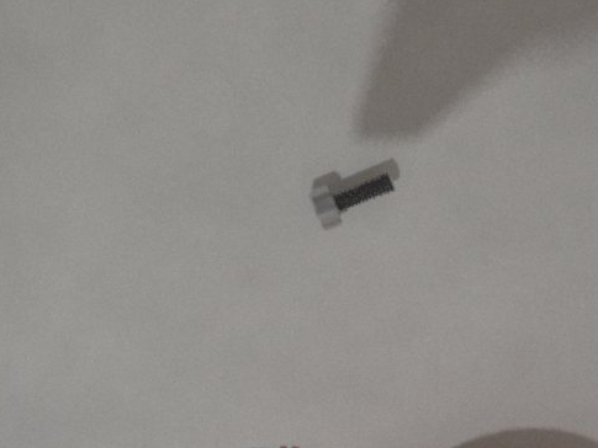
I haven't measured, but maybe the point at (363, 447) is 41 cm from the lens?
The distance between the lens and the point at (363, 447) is 25 cm.
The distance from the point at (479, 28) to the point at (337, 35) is 5 cm.
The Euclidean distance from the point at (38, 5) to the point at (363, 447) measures 20 cm.
